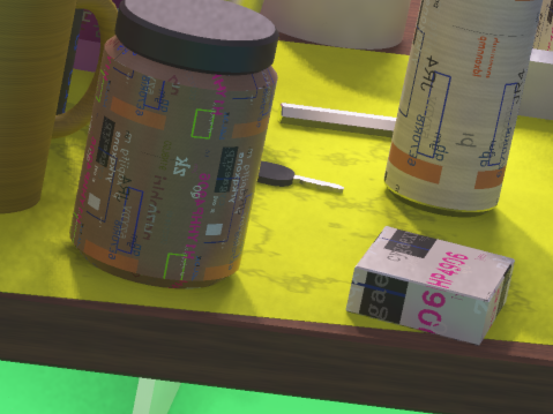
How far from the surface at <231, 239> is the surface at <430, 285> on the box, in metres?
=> 0.08 m
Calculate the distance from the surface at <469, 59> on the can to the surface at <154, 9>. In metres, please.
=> 0.2 m
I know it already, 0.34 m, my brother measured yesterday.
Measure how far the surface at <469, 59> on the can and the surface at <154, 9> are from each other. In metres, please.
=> 0.34 m
